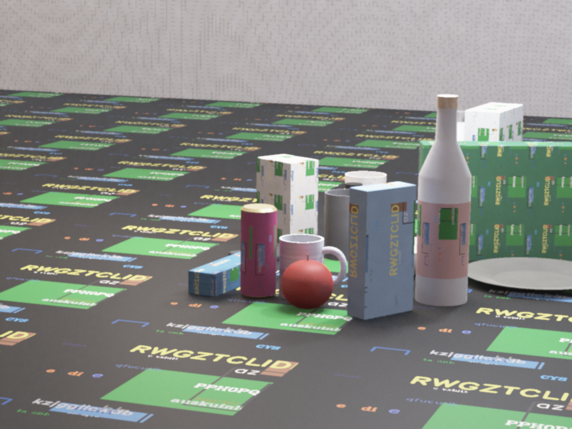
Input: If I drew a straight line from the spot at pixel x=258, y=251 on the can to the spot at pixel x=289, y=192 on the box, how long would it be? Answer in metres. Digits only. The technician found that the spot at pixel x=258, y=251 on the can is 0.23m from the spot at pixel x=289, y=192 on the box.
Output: 0.23
